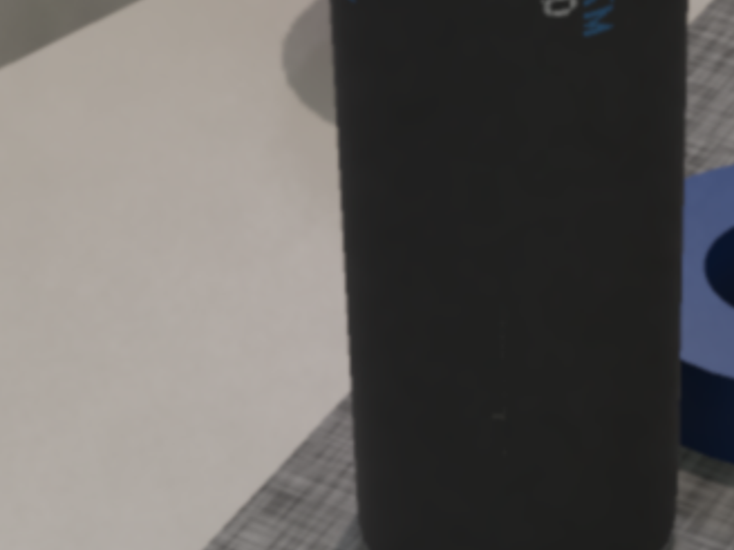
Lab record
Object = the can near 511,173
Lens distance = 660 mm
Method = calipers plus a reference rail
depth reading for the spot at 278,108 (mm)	905
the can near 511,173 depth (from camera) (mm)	660
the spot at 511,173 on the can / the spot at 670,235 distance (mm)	49
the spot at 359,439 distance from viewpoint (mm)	734
